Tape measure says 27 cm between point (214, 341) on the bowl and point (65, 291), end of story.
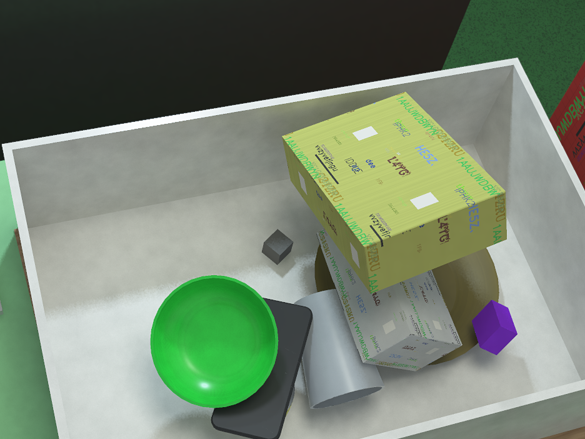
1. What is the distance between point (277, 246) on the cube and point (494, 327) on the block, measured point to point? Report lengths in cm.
It comes to 34.8 cm.
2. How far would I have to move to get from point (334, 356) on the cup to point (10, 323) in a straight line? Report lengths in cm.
It comes to 48 cm.
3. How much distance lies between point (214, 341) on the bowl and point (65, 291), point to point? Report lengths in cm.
Using the given value, 27 cm.
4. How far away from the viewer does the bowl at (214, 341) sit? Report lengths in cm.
Depth: 137.9 cm.
